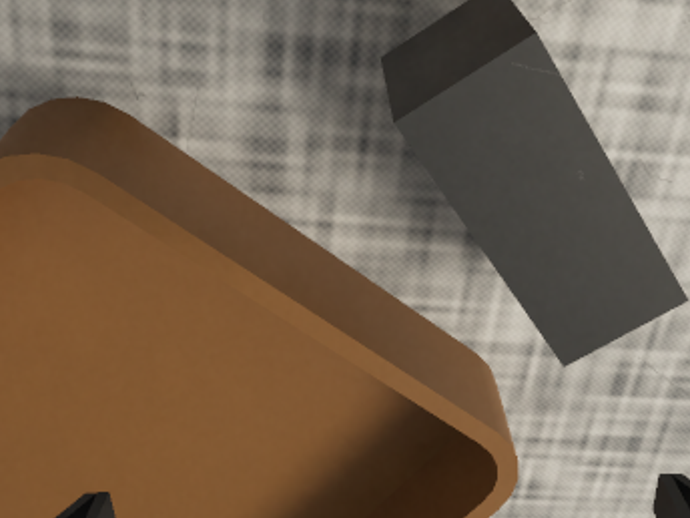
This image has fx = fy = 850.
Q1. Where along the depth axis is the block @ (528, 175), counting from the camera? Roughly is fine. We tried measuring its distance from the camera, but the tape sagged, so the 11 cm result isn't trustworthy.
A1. 14 cm.

